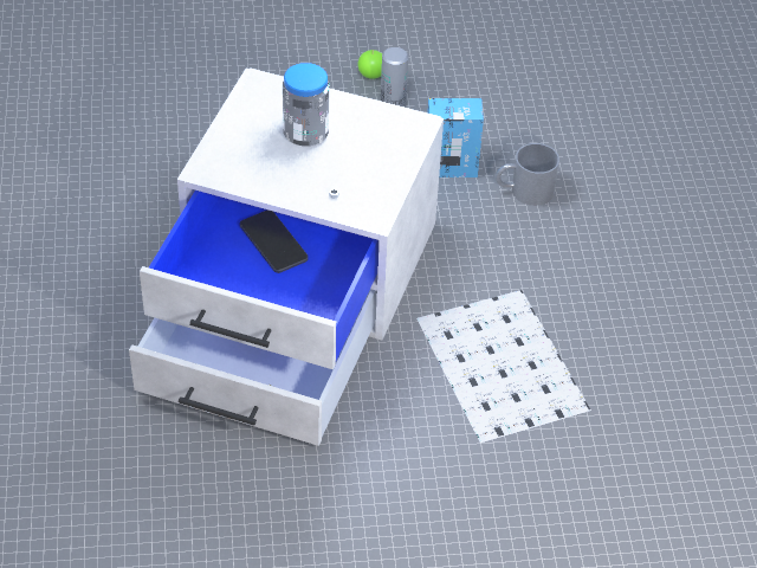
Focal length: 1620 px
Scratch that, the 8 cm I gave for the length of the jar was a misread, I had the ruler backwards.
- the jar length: 15 cm
